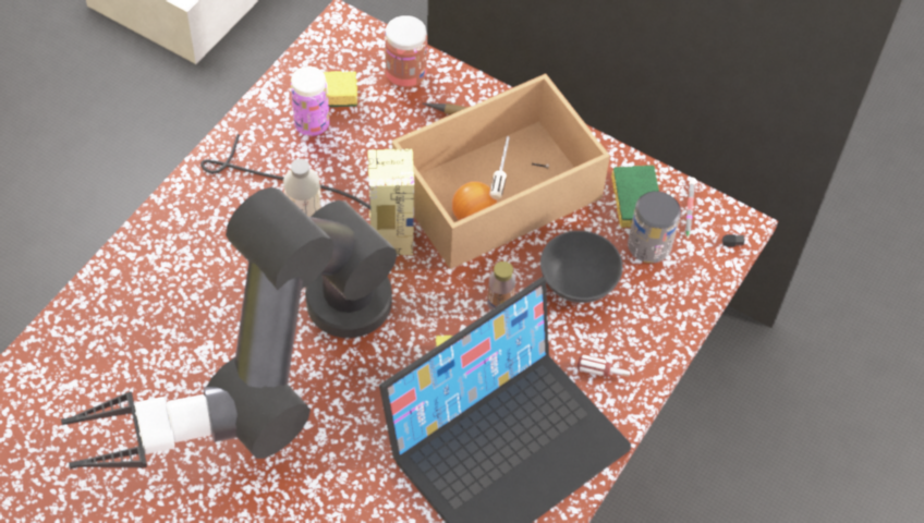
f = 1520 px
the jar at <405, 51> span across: 0.07 m
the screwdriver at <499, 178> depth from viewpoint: 2.51 m
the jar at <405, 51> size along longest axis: 0.13 m
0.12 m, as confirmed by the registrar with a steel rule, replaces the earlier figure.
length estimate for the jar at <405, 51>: 0.12 m
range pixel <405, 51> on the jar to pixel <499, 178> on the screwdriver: 0.29 m
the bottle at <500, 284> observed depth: 2.3 m
